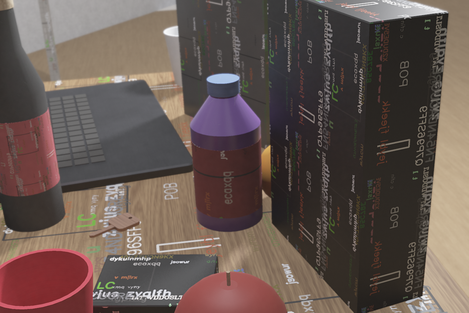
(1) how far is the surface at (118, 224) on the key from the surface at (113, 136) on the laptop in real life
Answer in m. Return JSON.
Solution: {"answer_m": 0.217}
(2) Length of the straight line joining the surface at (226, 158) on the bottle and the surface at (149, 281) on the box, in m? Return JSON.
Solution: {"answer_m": 0.143}
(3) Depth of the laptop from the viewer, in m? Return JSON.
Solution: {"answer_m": 0.838}
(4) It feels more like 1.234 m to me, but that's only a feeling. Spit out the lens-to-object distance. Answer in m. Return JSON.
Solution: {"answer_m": 0.838}
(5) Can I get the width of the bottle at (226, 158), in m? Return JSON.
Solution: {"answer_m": 0.065}
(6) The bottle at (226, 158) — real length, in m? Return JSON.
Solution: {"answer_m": 0.151}
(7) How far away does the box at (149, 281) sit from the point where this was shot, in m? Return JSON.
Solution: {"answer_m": 0.512}
